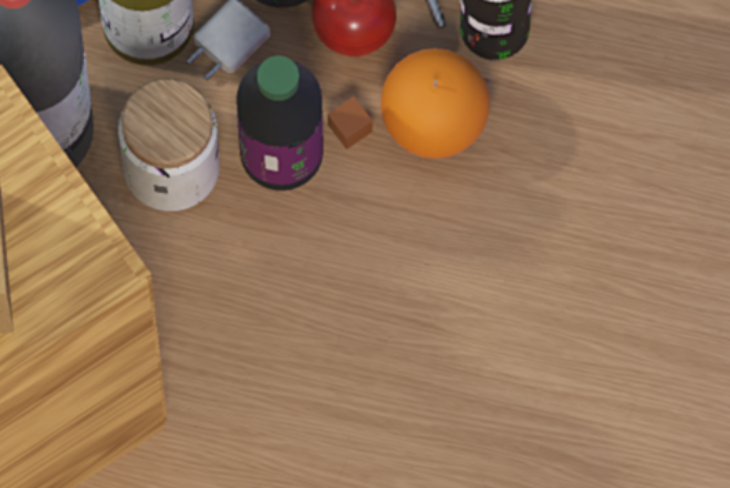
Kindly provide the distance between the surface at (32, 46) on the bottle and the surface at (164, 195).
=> 0.23m
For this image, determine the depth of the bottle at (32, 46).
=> 4.42m
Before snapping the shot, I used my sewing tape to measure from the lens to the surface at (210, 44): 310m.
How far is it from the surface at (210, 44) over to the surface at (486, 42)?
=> 0.21m
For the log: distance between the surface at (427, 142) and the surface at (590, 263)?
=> 0.15m
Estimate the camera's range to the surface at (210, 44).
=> About 4.67m, going by the photo. Is 310m a typo?
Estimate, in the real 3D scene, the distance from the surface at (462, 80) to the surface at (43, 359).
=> 0.49m
